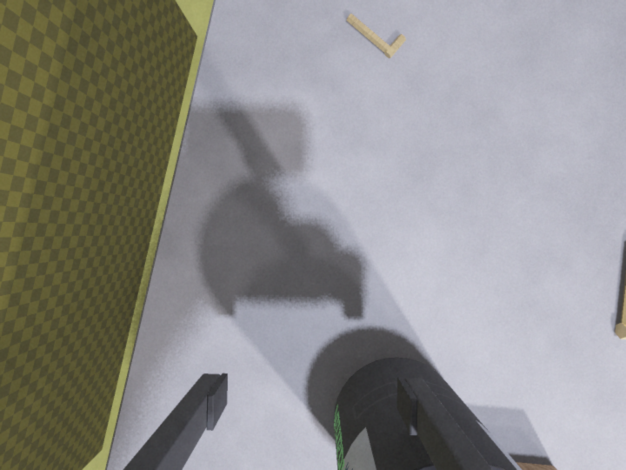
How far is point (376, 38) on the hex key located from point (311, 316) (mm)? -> 168 mm
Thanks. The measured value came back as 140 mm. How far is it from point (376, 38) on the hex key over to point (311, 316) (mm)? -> 140 mm
